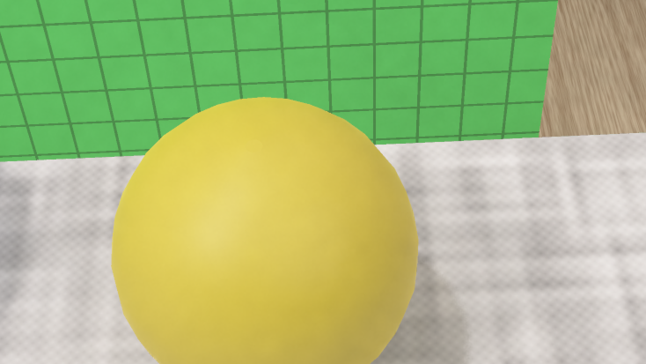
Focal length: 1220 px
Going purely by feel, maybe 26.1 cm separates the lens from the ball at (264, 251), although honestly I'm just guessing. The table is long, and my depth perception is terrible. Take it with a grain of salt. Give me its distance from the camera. 19.9 cm
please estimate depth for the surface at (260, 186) 20.1 cm
